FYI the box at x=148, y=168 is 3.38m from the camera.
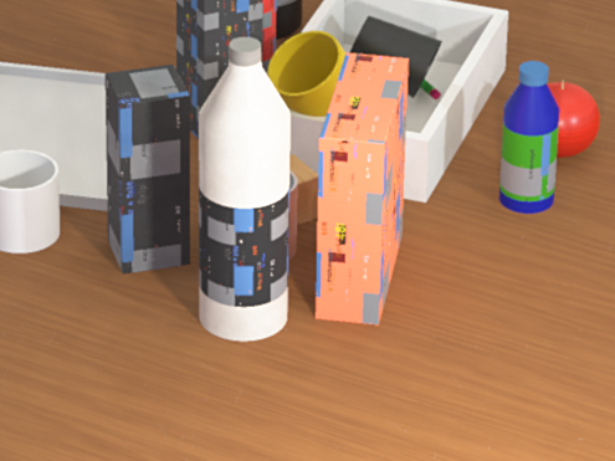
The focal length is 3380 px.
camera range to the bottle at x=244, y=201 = 3.25m
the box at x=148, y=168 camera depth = 3.38m
